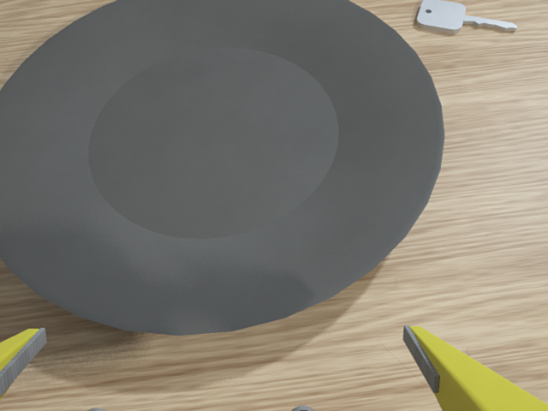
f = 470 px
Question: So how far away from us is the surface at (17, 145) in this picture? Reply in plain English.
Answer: I'd estimate 23.3 cm.

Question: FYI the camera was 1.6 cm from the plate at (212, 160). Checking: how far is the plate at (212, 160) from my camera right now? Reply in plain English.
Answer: About 23.6 cm, going by the photo. Is 1.6 cm a typo?

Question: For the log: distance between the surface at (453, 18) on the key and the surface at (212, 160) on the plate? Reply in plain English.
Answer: roughly 17.6 cm

